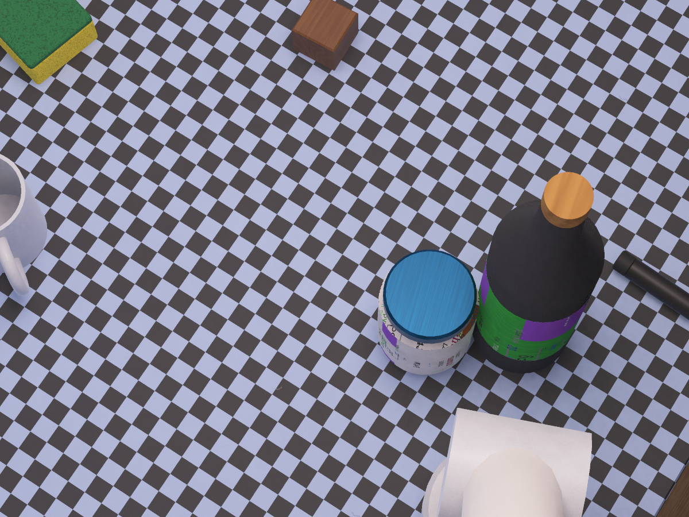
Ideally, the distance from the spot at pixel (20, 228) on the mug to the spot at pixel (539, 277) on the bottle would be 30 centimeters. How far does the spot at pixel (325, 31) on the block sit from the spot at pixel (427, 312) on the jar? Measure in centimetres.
26.6
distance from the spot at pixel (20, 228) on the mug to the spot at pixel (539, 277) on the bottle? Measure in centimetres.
40.2
